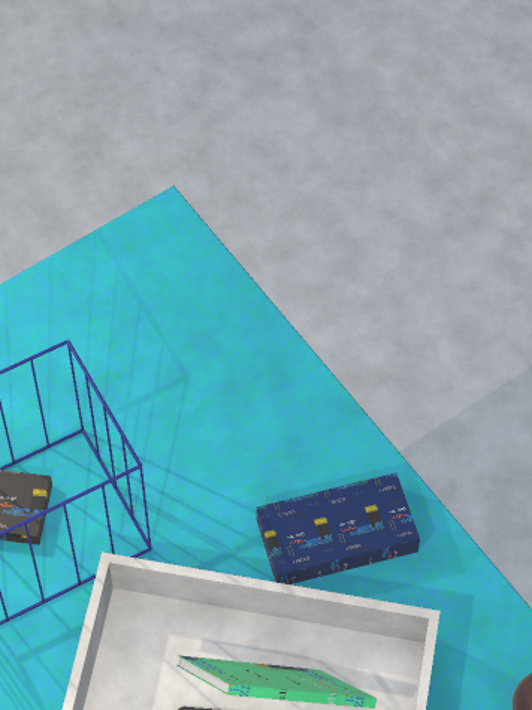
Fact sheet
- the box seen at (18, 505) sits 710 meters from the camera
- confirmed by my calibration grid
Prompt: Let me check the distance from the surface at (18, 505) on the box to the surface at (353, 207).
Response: About 1.27 meters.

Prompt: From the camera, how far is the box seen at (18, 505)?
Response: That 710 meters doesn't fit this picture. I'd estimate 2.39 meters.

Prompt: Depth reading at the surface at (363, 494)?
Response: About 2.39 meters.

